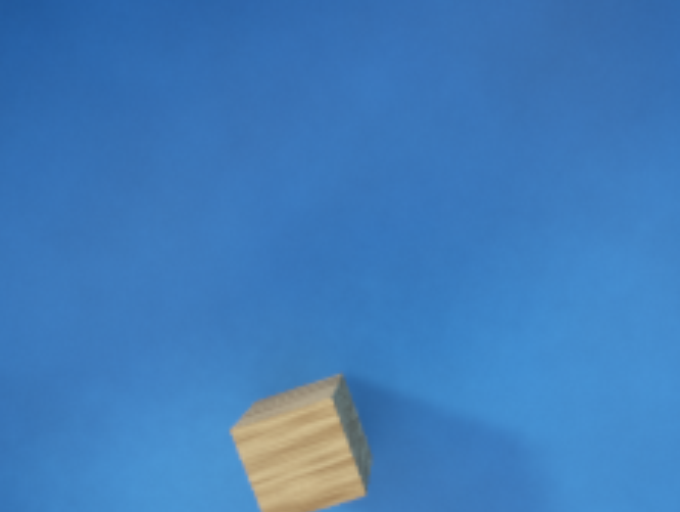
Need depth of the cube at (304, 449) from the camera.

13cm

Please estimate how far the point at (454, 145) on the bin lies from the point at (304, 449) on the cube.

7.4cm

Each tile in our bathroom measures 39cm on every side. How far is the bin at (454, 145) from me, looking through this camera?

14.5cm

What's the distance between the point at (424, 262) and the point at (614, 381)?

5.3cm

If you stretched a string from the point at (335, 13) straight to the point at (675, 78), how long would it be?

7.6cm

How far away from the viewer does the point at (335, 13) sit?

14.7cm

